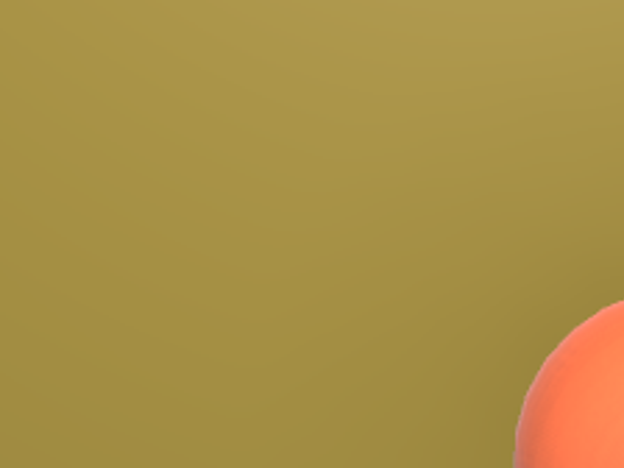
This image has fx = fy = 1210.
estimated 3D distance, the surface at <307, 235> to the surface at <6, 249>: 4.2 centimetres
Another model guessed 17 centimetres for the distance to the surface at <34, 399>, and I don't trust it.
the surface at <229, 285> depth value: 16.9 centimetres
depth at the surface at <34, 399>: 17.4 centimetres
